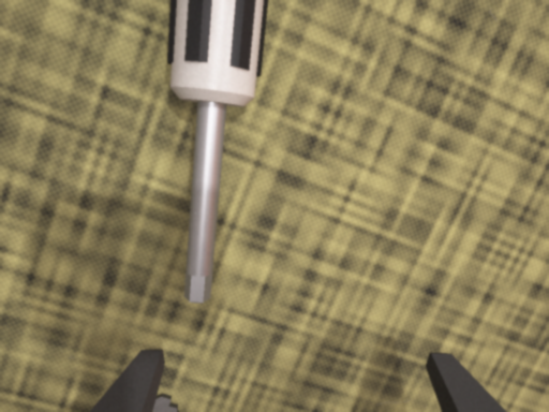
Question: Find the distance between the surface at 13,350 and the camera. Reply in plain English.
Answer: The distance between the lens and the surface at 13,350 is 14.8 cm.

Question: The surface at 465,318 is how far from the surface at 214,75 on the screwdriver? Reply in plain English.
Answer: In the real scene, the surface at 214,75 on the screwdriver and the surface at 465,318 are separated by 14 cm, point to point.

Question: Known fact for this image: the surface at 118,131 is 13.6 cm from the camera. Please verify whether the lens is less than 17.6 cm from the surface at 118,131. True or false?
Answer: true

